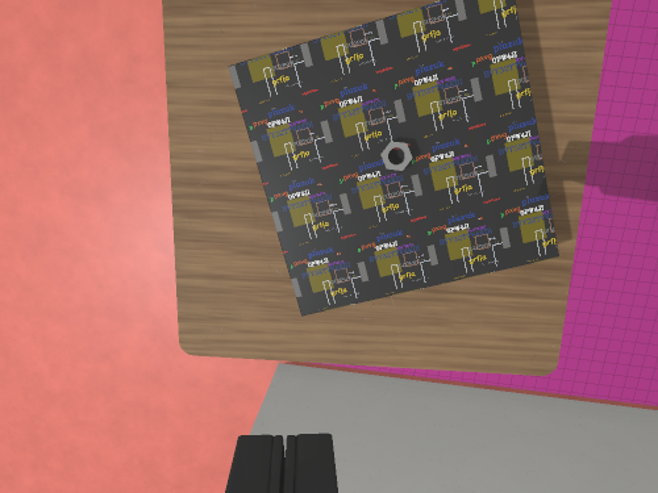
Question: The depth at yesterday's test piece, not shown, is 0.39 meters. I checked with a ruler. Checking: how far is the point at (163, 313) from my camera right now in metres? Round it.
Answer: Estimated at 1.06 meters.

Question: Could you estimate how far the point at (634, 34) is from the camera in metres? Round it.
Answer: I'd say 0.31 meters.

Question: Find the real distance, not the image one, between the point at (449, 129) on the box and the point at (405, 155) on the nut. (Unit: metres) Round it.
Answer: Around 0.04 meters.

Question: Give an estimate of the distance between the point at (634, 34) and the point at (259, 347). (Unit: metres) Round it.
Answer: I'd say 0.38 meters.

